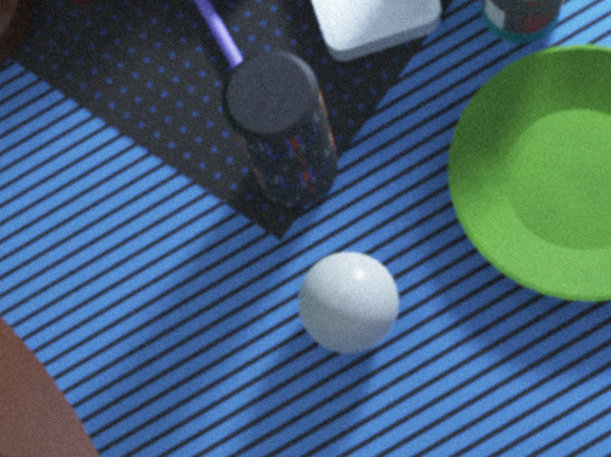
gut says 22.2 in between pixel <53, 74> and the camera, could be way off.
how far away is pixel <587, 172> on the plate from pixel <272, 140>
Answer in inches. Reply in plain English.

Around 8.7 in, point to point.

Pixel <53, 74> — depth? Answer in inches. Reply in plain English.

Estimated at 29.4 in.

